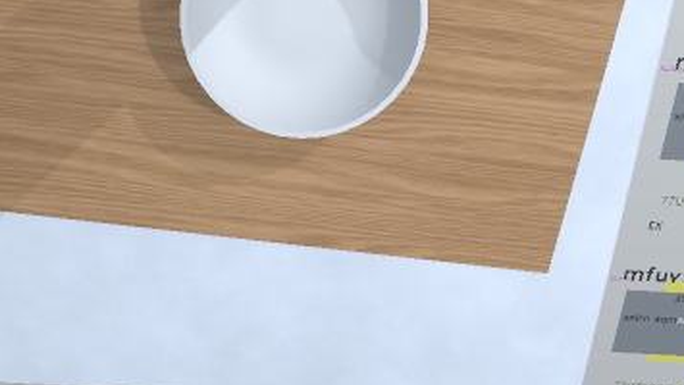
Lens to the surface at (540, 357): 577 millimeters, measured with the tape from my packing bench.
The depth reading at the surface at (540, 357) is 577 millimeters.
